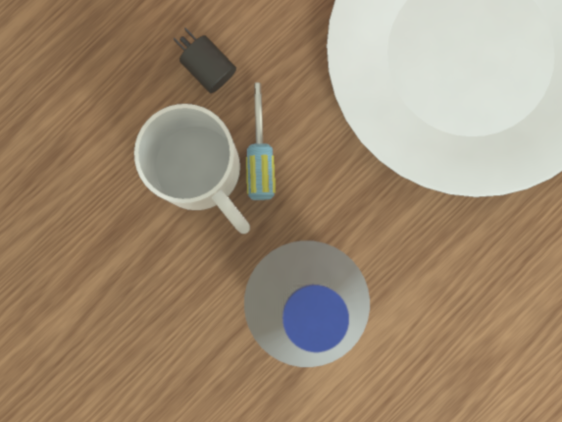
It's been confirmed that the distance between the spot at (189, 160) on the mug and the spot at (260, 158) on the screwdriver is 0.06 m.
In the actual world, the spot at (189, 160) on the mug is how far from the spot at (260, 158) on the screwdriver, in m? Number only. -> 0.06
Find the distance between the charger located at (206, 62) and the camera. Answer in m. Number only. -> 0.59
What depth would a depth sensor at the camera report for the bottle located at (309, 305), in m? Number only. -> 0.32
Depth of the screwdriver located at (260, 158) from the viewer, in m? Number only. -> 0.59
